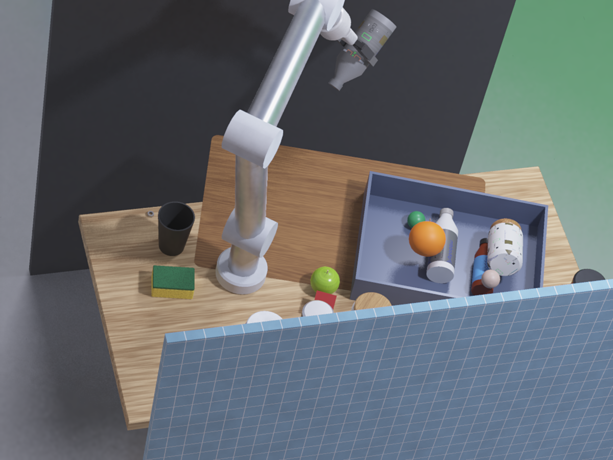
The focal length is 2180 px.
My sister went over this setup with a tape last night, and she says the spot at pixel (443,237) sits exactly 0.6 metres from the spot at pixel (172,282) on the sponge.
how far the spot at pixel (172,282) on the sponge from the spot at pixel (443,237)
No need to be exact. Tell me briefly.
Based on your figure, 0.6 metres.
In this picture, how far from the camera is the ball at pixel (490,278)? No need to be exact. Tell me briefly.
Depth: 4.8 metres.
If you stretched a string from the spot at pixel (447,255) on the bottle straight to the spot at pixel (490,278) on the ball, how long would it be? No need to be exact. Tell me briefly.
0.1 metres
